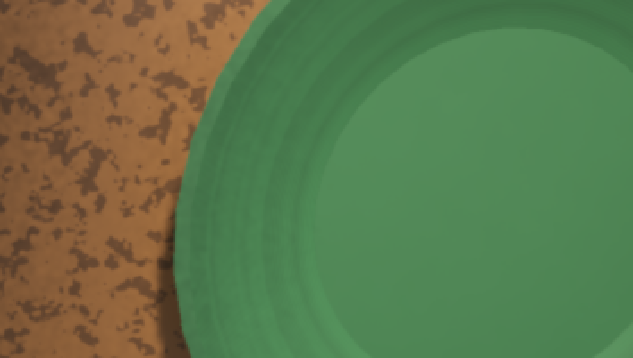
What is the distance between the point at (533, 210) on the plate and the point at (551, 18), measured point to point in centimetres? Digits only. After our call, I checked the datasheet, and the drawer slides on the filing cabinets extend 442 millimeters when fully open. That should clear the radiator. 4.3
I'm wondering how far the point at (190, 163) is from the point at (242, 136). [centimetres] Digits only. 1.3
